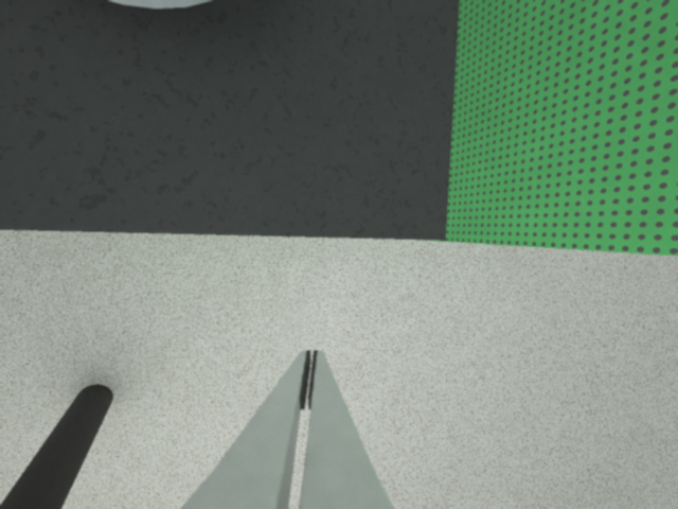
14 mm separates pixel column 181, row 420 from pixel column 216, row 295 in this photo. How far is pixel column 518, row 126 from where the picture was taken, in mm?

approx. 519 mm

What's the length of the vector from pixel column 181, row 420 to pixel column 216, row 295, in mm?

Roughly 411 mm. The 14 mm figure must have the wrong number or unit.

